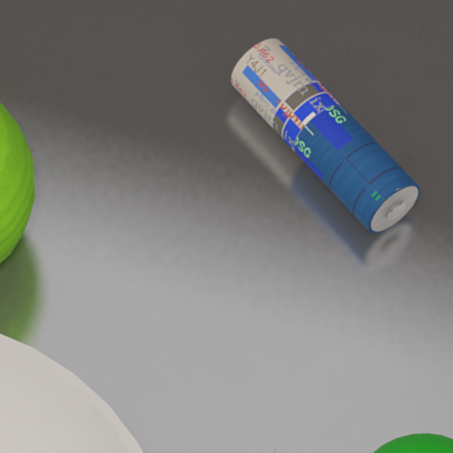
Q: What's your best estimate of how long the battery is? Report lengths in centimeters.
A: 7.3 cm
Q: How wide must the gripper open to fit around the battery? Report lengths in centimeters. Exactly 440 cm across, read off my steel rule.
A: I think there's been a mix-up: it looks like 2.1 cm, not 440 cm.
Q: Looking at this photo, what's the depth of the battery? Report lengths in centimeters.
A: 71.4 cm
